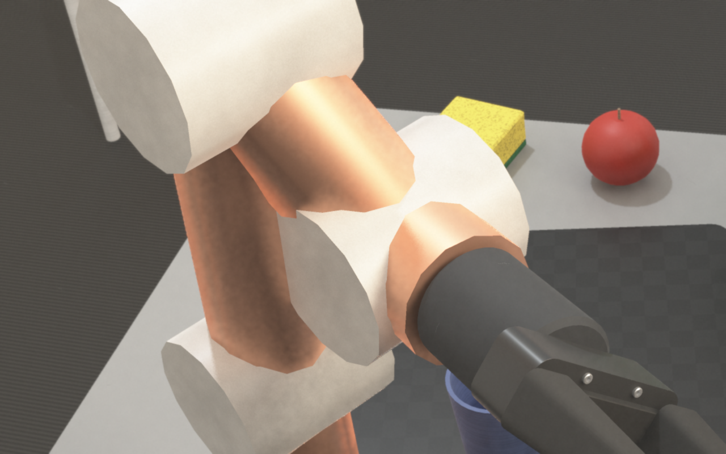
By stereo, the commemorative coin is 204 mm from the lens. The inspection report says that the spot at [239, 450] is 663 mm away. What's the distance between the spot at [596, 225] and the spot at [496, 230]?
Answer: Measured in 3D, the distance from the spot at [596, 225] to the spot at [496, 230] is 417 mm.
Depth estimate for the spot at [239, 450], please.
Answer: The distance from the camera to the spot at [239, 450] is 663 mm.
